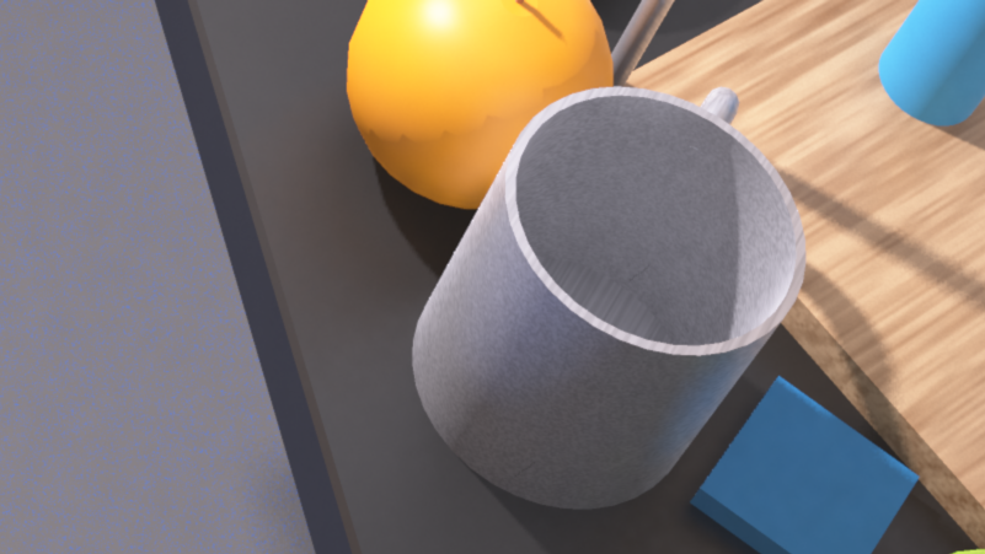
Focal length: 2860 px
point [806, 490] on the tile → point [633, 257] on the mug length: 9 centimetres
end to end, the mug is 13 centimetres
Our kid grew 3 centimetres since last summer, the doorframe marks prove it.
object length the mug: 13 centimetres
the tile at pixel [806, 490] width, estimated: 5 centimetres
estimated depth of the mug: 87 centimetres
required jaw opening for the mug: 9 centimetres
